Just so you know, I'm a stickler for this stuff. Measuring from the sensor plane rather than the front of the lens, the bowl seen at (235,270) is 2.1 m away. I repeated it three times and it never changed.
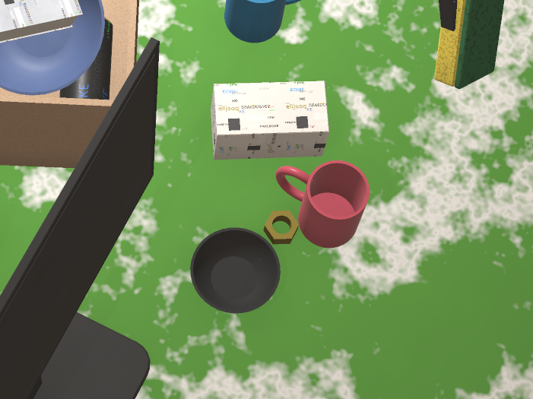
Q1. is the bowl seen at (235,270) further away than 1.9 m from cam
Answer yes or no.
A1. Yes

